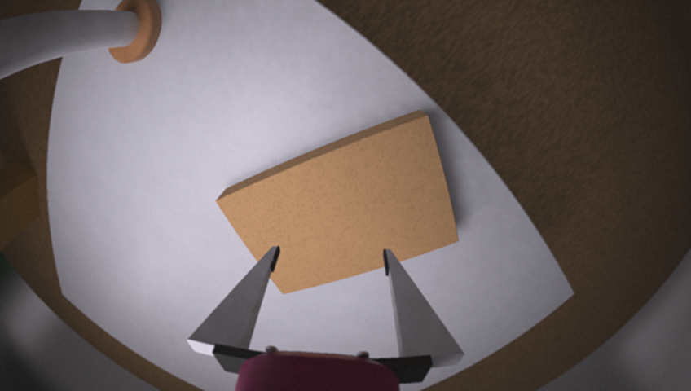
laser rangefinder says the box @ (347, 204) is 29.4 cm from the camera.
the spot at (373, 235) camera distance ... 31.3 cm
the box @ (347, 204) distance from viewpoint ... 29.4 cm
